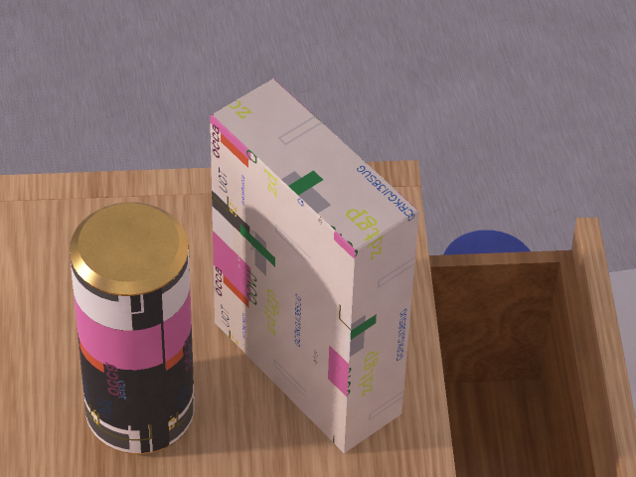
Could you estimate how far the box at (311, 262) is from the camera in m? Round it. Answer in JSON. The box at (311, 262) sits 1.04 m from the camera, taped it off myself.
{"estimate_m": 1.04}
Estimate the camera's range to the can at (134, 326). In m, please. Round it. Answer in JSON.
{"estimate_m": 1.03}
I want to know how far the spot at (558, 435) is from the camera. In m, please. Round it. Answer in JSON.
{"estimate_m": 1.28}
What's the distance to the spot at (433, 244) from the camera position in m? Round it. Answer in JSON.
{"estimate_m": 2.5}
